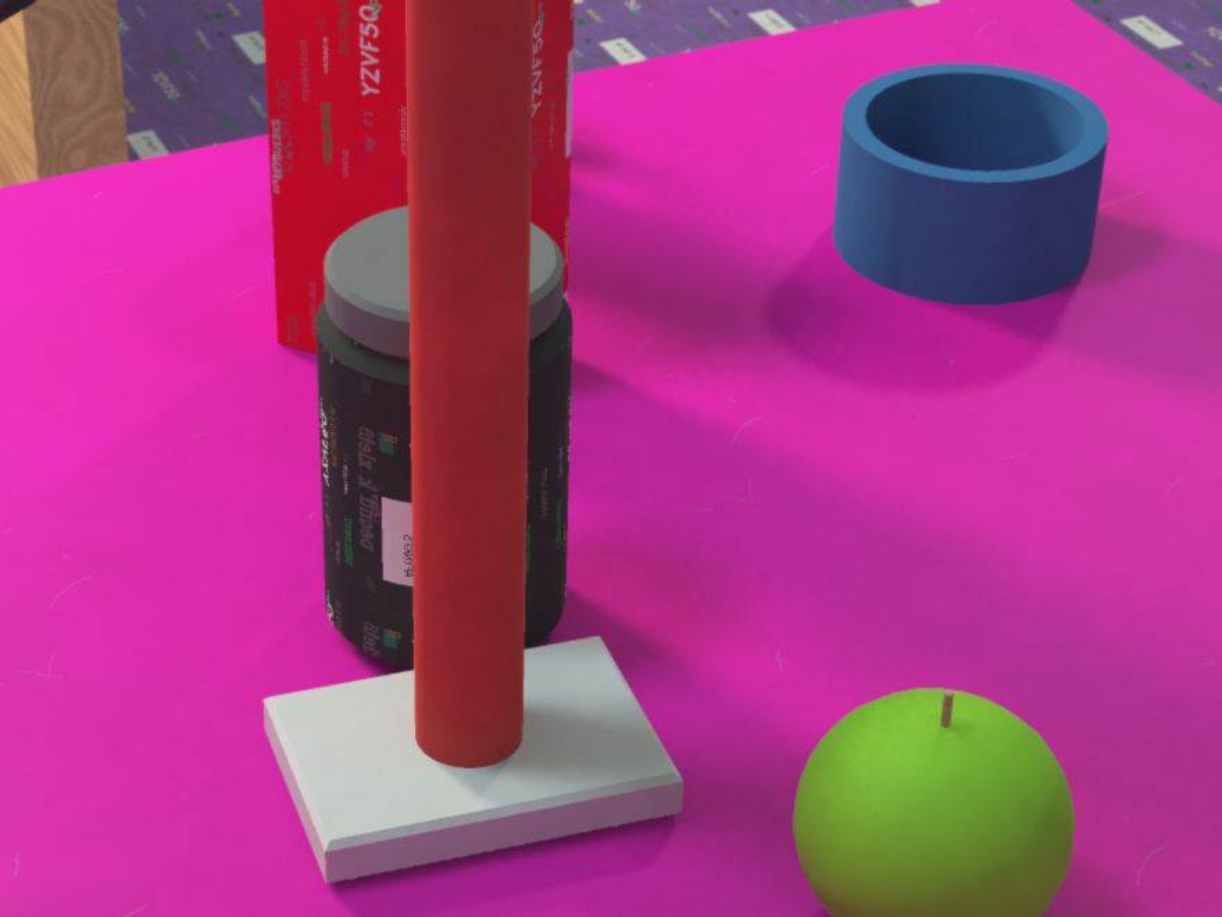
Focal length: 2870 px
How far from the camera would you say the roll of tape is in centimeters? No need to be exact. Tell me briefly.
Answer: Roughly 98 cm from the viewpoint.
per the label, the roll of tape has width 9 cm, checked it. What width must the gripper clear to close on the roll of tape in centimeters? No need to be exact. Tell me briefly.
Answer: 9 cm wide.
